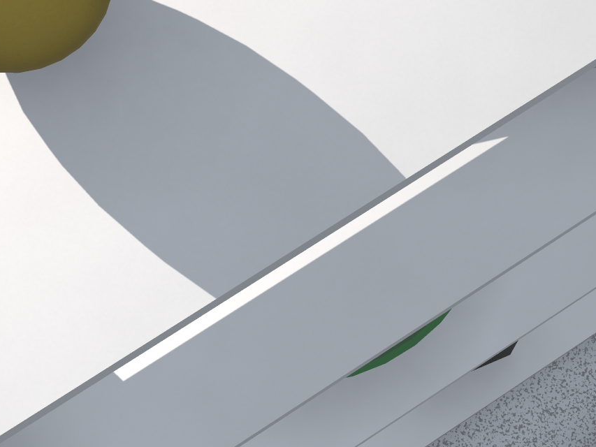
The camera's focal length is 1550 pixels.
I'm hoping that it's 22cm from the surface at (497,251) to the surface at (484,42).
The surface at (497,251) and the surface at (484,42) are 18cm apart.
